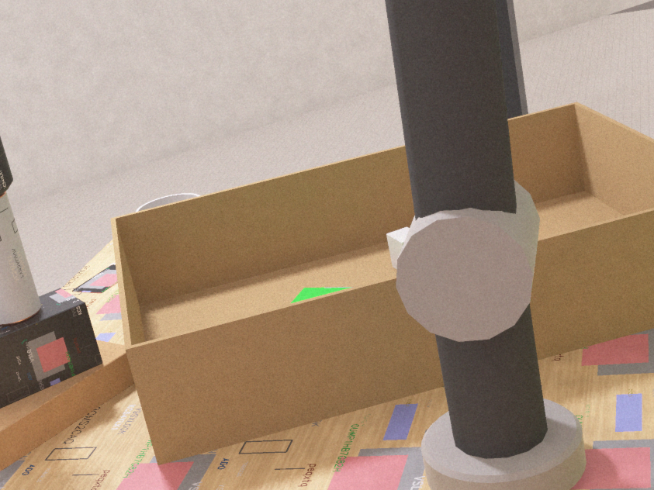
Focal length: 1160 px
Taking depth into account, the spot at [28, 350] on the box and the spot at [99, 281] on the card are 39 cm apart.
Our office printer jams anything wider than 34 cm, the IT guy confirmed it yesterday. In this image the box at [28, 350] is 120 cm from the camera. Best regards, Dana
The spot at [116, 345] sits 129 cm from the camera.
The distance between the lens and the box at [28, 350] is 120 cm.
